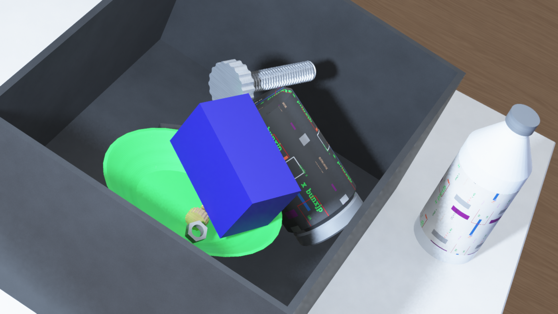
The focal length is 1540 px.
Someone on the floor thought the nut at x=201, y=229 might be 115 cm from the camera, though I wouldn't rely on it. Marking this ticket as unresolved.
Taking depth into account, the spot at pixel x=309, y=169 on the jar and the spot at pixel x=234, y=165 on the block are 16 cm apart.
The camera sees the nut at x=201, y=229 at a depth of 129 cm.
